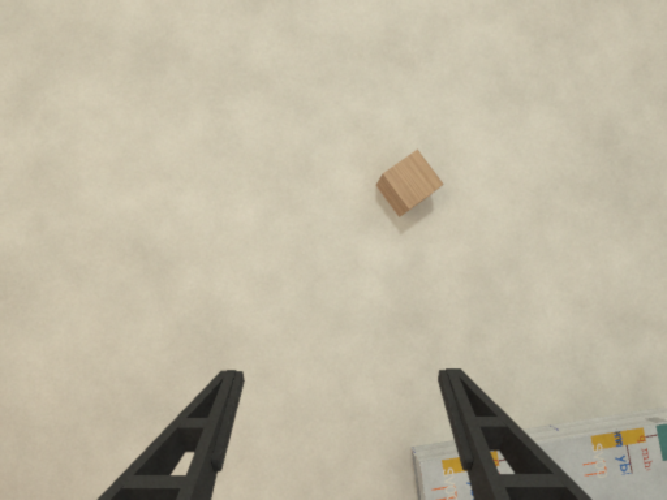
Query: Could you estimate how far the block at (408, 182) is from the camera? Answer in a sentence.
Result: It's roughly 29.2 cm from the lens.
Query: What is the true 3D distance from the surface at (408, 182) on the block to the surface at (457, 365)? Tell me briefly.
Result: ~14.3 cm
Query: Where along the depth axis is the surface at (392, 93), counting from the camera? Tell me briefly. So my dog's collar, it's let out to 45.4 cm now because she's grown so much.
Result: Close to 33.2 cm.
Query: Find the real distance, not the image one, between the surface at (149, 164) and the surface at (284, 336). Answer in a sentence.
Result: The distance is about 16.7 cm.
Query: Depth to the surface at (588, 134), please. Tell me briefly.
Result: 33.8 cm from the camera.
